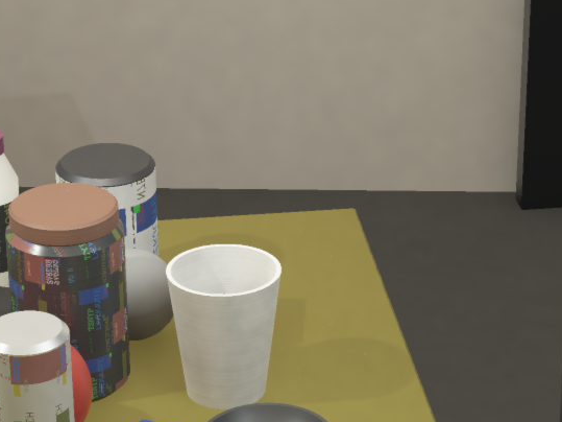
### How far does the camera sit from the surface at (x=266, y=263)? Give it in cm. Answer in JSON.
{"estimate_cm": 147}

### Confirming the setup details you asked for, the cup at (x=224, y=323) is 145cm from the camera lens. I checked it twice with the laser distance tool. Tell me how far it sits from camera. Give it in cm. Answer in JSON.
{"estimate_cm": 145}

